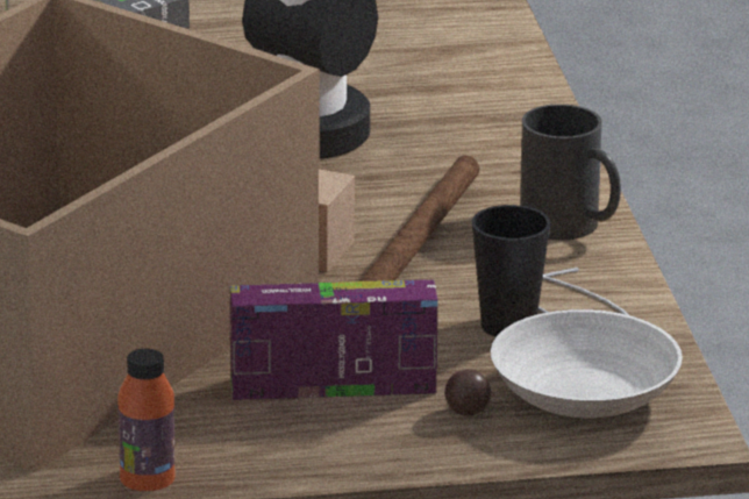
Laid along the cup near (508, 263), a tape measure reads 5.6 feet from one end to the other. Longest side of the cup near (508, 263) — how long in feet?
I think there's been a mix-up: it looks like 0.3 feet, not 5.6 feet.
